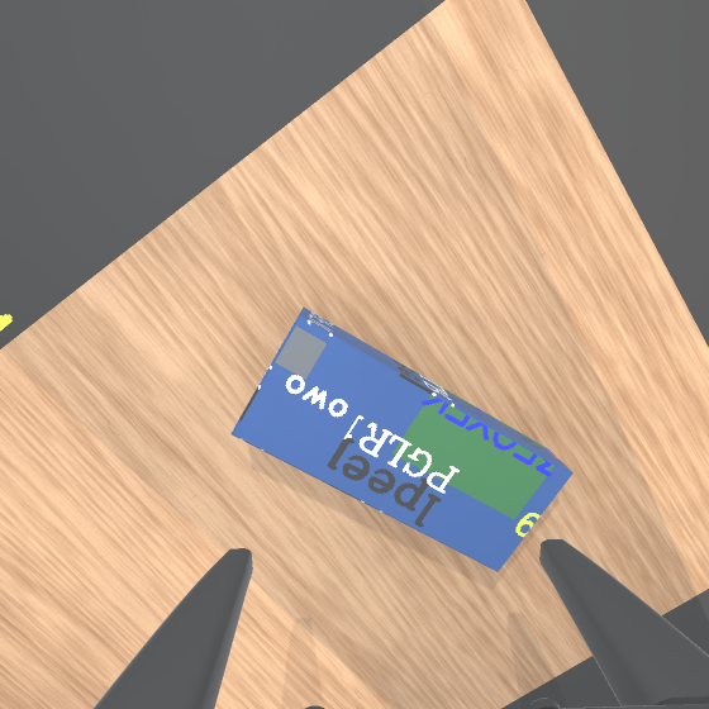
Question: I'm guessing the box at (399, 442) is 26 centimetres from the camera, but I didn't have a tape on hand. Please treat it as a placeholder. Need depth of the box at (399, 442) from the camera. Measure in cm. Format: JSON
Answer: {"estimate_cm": 15.6}

